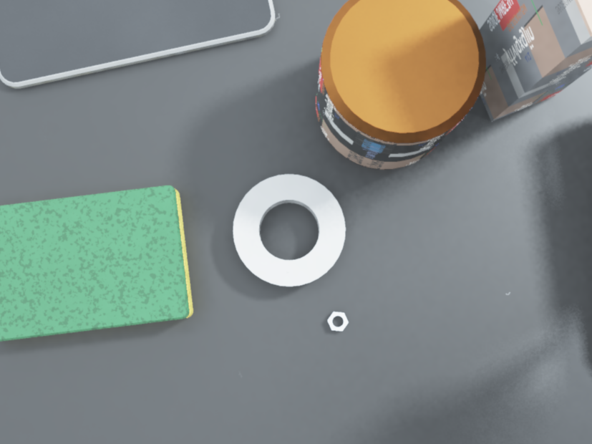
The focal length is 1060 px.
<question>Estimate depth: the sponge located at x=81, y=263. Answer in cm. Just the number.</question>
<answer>54.8</answer>
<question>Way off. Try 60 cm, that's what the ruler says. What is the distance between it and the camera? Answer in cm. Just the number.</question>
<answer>60</answer>
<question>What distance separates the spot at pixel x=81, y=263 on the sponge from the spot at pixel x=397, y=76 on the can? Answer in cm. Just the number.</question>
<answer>21.4</answer>
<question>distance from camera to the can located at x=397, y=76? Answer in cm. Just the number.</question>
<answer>51.4</answer>
